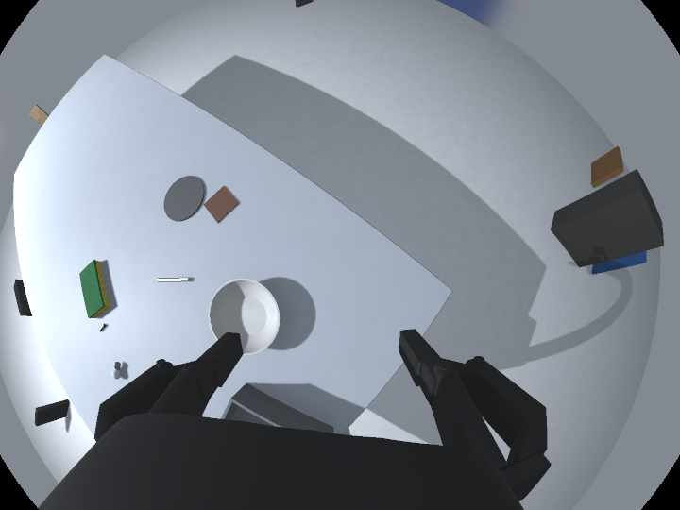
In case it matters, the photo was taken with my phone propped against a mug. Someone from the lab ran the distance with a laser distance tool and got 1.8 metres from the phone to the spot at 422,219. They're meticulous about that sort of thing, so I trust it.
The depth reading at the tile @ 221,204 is 0.562 metres.
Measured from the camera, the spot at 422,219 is 1.8 metres away.
